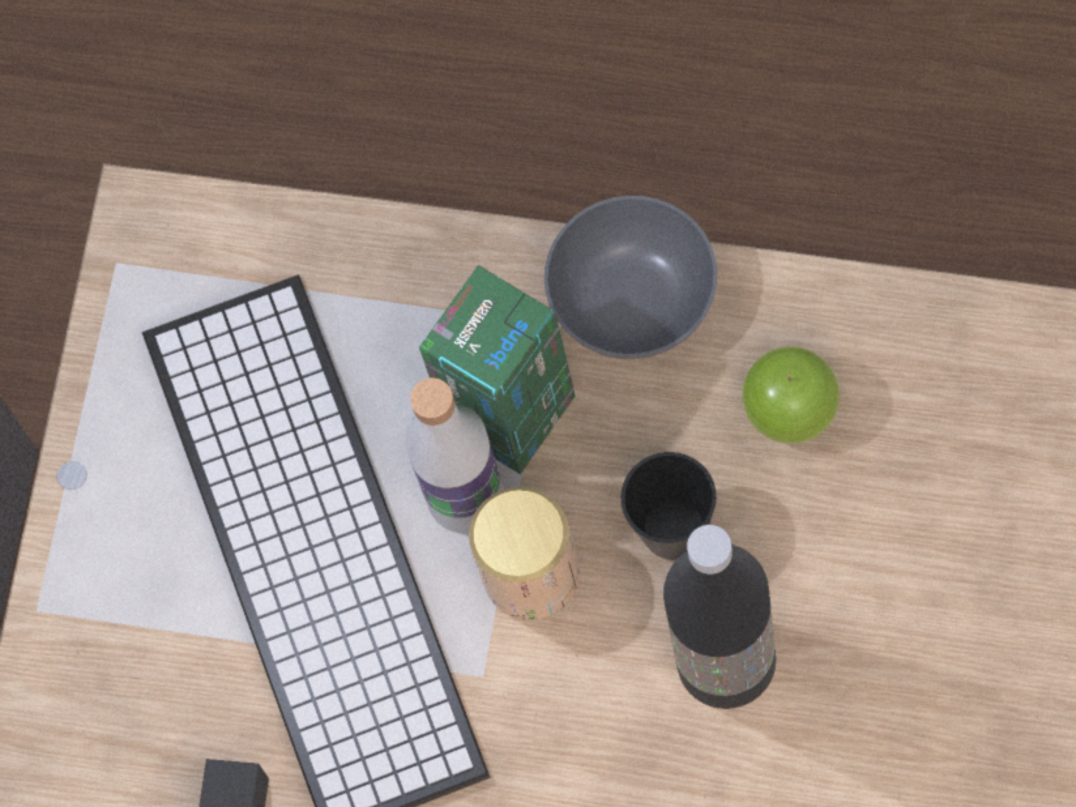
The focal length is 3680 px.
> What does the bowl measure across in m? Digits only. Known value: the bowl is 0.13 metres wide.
0.13
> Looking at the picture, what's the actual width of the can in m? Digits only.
0.07
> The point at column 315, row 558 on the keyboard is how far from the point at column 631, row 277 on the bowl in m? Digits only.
0.32
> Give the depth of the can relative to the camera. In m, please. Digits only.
2.66
